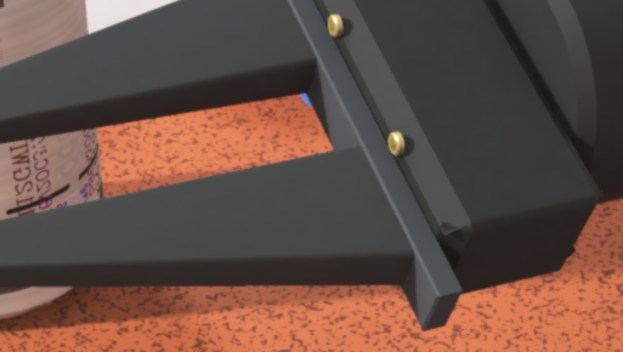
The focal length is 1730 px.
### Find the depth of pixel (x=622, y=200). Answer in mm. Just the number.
521

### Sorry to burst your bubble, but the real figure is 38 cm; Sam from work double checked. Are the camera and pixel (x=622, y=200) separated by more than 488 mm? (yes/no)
No

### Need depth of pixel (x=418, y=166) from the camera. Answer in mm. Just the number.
263

